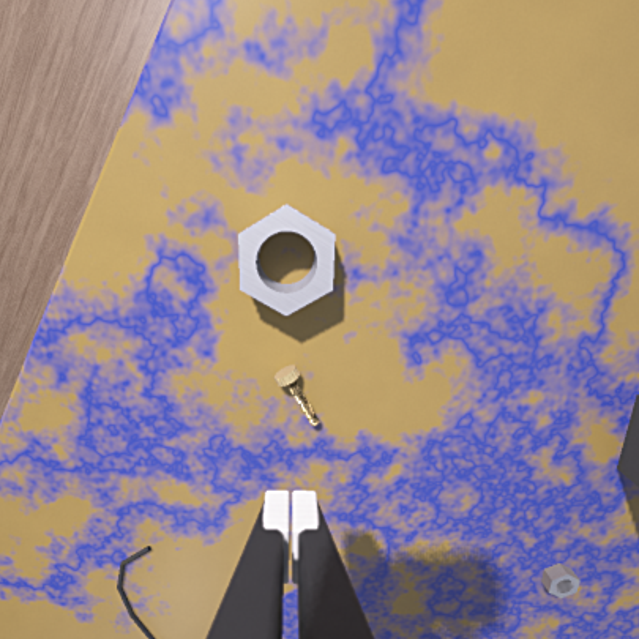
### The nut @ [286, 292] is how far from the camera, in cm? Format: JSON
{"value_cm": 18}

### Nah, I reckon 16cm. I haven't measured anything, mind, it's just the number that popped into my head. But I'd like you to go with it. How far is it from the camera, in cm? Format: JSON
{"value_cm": 18}

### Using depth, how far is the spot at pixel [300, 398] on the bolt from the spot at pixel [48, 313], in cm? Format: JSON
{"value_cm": 13}

